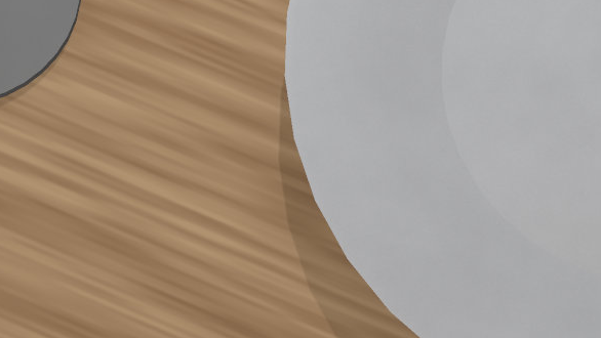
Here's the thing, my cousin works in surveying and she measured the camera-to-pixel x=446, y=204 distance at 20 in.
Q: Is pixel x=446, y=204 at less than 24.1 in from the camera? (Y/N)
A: Y
